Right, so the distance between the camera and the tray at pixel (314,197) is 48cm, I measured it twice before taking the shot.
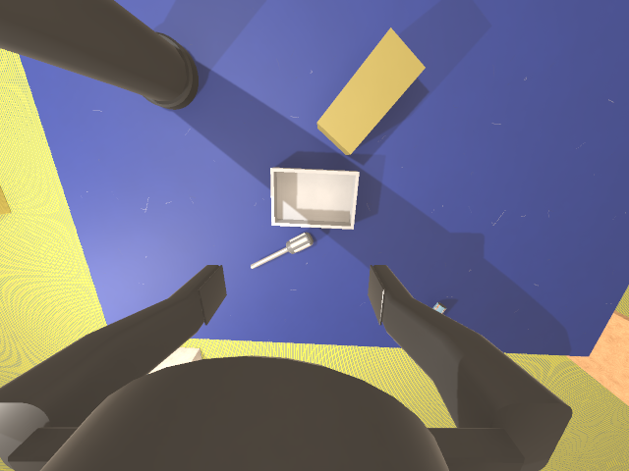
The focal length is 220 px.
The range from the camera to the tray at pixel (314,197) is 48cm.
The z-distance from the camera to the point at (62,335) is 167.6cm.
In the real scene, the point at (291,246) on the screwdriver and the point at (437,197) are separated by 33cm, point to point.
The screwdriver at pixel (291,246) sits 48.7cm from the camera.
